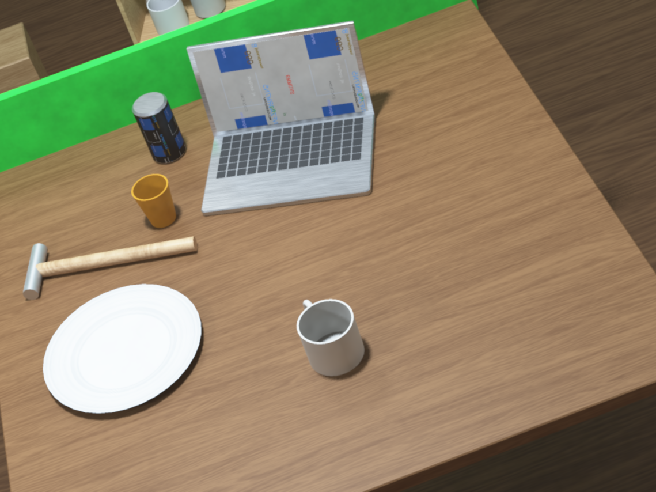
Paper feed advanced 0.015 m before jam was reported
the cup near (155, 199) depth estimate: 2.3 m
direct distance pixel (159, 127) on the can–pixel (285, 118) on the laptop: 0.2 m
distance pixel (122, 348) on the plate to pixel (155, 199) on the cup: 0.3 m
